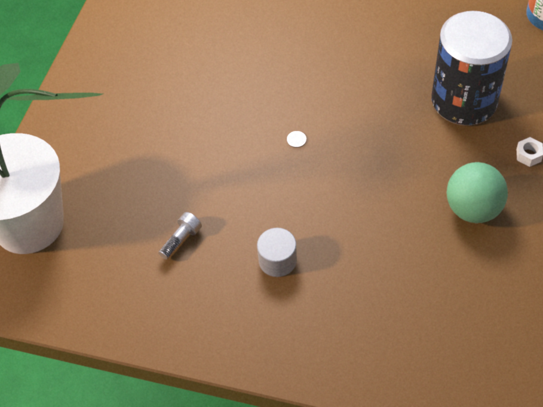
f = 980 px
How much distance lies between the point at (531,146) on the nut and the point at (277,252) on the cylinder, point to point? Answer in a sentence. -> A string stretched from the point at (531,146) on the nut to the point at (277,252) on the cylinder would measure 30.5 cm.
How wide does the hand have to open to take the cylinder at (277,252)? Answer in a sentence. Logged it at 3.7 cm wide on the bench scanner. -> The physical width of the cylinder at (277,252) comes out to 3.7 cm.
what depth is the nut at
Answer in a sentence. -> The nut sits 107.6 cm from the camera.
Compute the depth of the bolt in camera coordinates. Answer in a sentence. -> The camera is separated from the bolt by 99.4 cm.
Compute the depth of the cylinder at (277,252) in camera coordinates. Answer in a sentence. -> The camera sees the cylinder at (277,252) at a depth of 96.3 cm.
